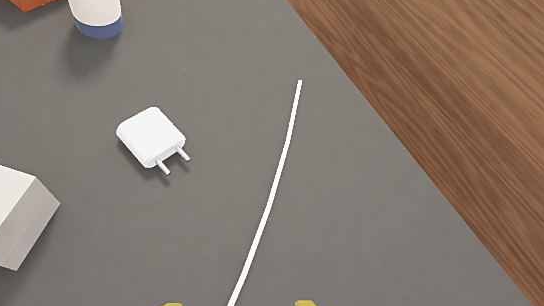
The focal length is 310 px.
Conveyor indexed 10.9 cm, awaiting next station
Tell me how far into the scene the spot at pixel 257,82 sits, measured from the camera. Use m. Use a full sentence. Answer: The z-distance from the camera to the spot at pixel 257,82 is 0.315m.
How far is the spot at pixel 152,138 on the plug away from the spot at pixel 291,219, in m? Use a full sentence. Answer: Measured point to point, the spot at pixel 152,138 on the plug and the spot at pixel 291,219 are 0.128m apart.
